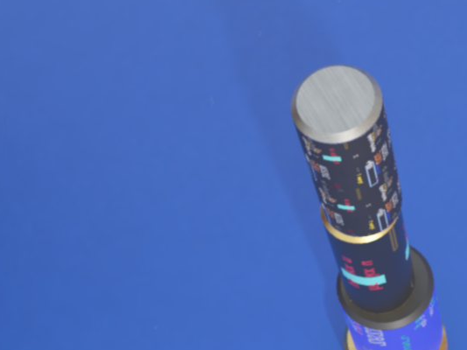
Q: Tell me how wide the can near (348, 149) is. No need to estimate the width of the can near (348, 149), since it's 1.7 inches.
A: 1.7 inches
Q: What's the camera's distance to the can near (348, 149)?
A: 23.1 inches
